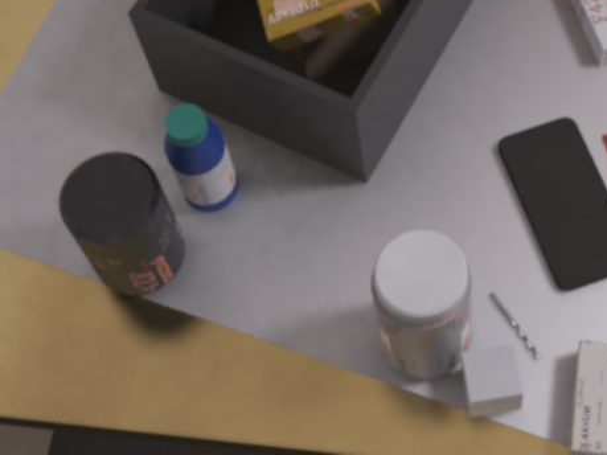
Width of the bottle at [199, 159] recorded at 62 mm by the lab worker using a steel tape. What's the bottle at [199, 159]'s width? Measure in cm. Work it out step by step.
True span = 6.2 cm (from the question)
No estimate is needed, so the answer is 6.2 cm.
